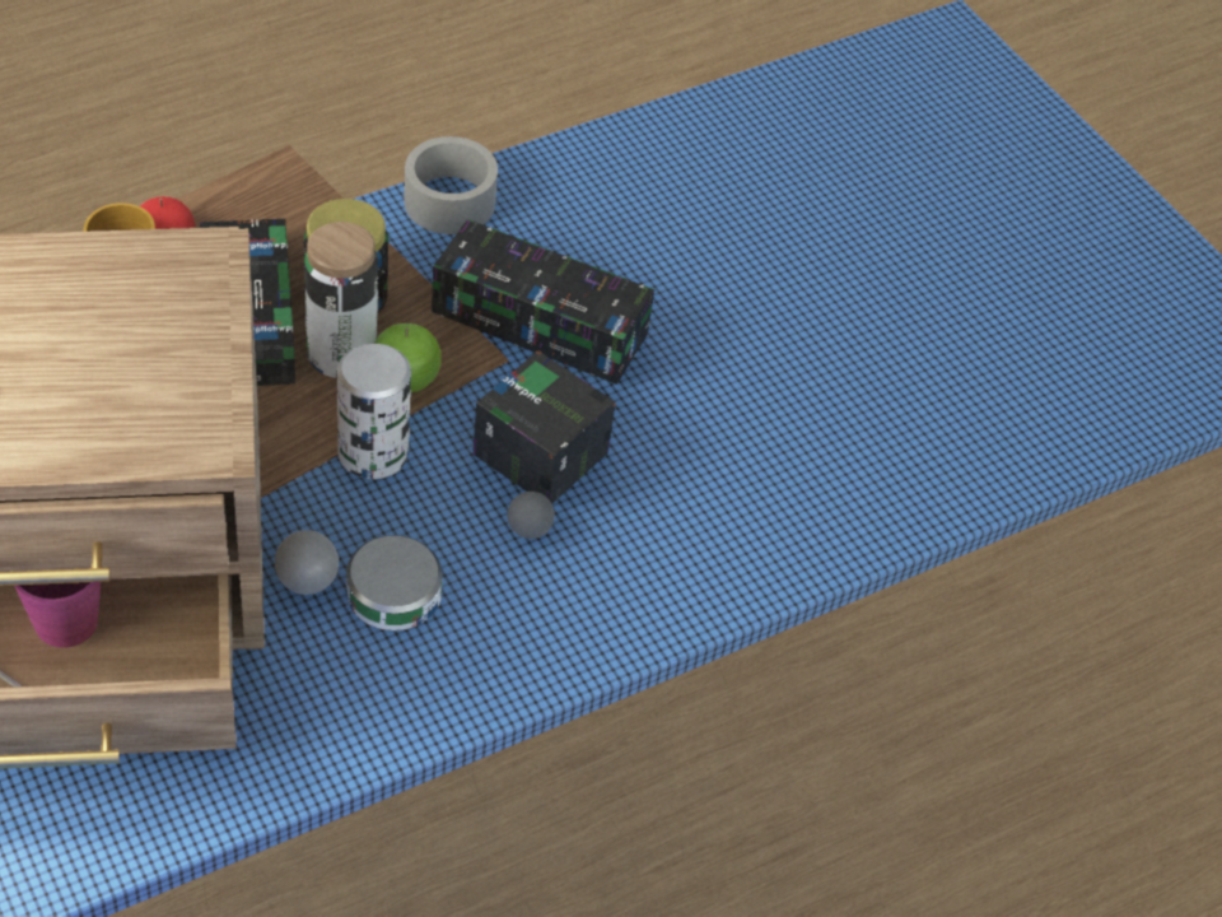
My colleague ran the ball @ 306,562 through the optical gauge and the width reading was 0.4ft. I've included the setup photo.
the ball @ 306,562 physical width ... 0.4ft.
